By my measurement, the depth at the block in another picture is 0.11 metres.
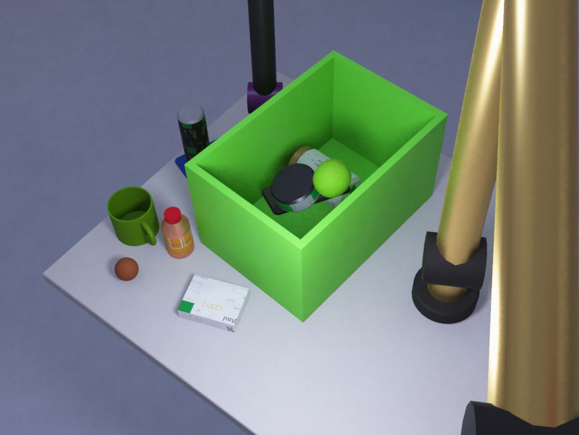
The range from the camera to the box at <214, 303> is 1.291 metres.
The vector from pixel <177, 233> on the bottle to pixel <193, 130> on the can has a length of 0.221 metres.
